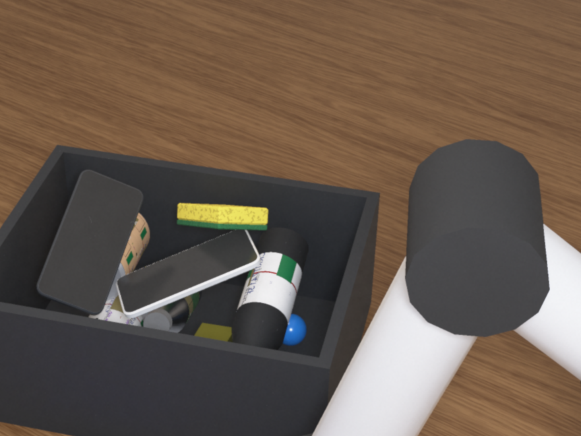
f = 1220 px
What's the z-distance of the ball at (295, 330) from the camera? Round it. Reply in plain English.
That's 56 inches.
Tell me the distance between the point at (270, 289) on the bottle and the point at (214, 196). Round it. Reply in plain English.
Around 6 inches, point to point.
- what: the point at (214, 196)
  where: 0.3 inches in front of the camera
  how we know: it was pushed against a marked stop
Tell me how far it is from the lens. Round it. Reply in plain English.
About 58 inches, going by the photo. Is 0.3 inches a typo?
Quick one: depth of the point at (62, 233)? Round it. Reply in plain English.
That's 53 inches.
